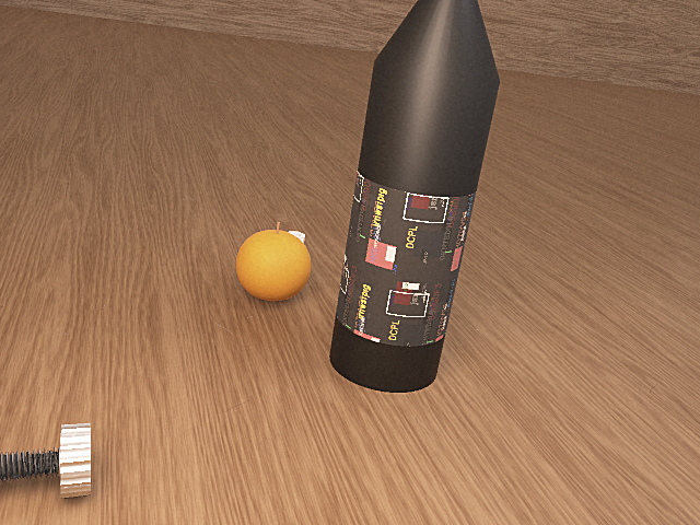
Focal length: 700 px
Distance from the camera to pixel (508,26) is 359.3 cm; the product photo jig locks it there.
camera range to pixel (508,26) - 359.3 cm.
